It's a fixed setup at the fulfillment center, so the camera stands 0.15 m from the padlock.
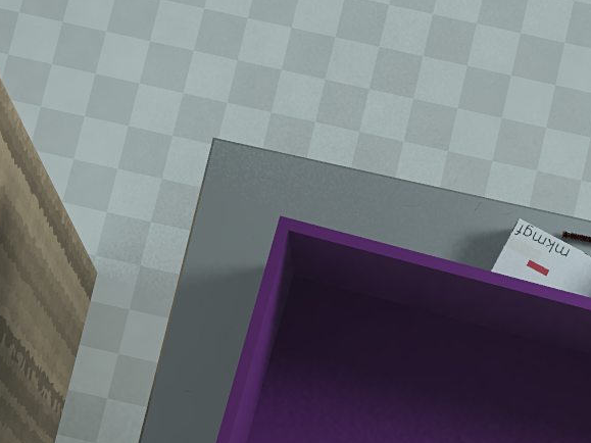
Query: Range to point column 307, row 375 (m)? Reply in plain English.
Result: It's 1.94 m away.
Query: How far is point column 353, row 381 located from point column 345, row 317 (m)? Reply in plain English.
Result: Estimated: 0.05 m.
